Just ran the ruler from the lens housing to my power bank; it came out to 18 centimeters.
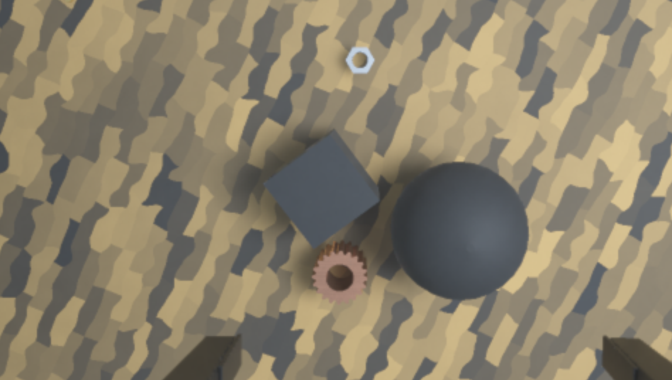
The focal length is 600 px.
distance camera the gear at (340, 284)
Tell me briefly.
32 centimeters or so.
